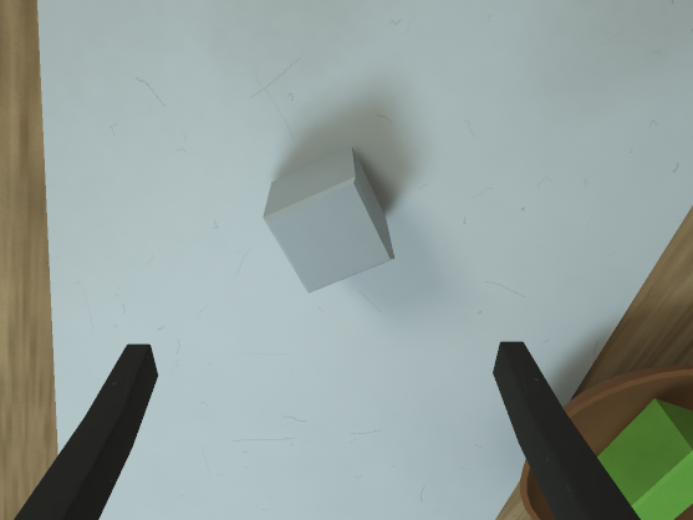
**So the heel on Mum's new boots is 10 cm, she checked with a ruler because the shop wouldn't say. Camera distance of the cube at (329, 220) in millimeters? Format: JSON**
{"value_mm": 162}

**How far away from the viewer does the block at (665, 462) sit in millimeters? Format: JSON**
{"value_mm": 226}

